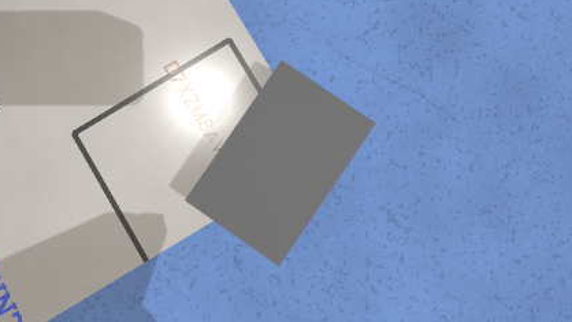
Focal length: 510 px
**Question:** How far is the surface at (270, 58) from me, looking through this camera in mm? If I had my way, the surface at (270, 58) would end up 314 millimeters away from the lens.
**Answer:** 172

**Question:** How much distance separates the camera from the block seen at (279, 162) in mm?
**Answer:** 148

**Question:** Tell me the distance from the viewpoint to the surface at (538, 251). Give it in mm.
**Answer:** 165

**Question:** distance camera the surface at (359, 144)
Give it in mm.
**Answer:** 148

